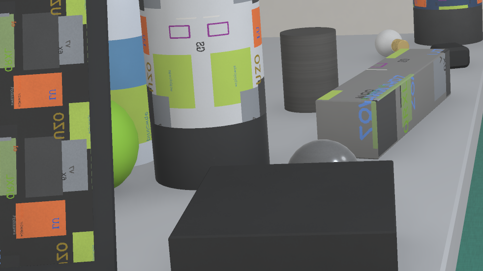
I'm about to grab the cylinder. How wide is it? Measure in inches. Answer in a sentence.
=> The true width of the cylinder is 1.8 in.
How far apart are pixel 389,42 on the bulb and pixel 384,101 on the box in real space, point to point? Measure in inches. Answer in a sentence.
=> The vector from pixel 389,42 on the bulb to pixel 384,101 on the box has a length of 14 in.
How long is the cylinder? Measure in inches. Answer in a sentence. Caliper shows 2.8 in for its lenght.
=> The overall length of the cylinder works out to 2.8 in.
